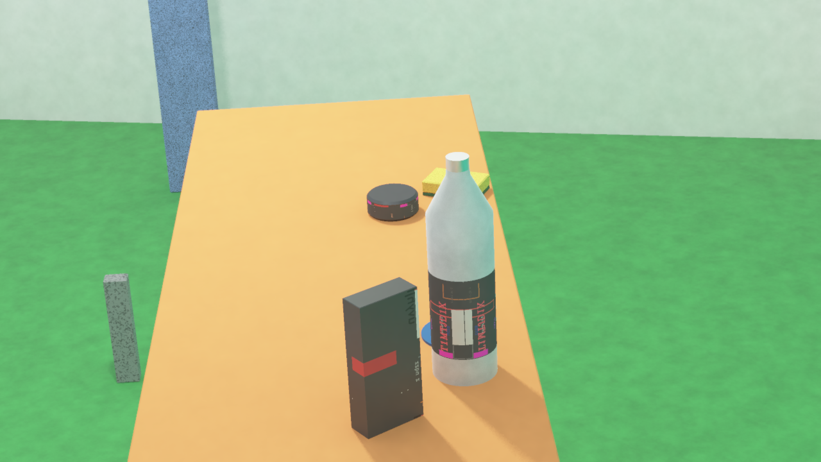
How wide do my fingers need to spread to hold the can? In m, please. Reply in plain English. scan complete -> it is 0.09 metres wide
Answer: According to the information above, 0.09 metres.
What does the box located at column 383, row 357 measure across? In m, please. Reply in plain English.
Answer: 0.1 metres wide.
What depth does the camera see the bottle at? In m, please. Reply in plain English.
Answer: The camera is 2.25 metres from the bottle.
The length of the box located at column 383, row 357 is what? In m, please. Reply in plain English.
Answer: 0.21 metres.
